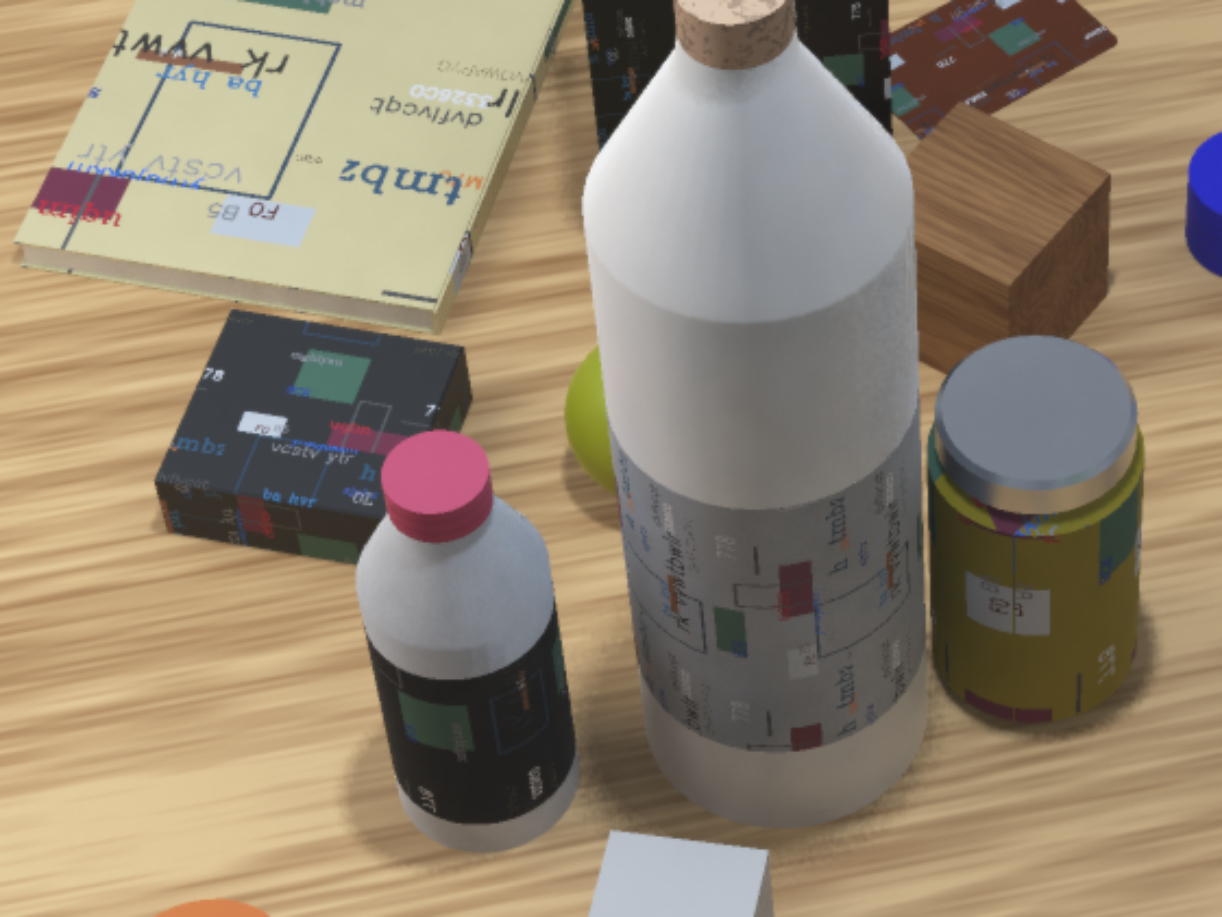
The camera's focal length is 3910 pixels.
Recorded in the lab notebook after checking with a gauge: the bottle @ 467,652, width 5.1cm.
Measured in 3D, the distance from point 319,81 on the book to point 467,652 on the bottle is 32cm.
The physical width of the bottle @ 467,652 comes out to 5.1cm.
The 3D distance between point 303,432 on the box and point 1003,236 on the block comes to 22cm.
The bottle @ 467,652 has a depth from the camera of 104.5cm.
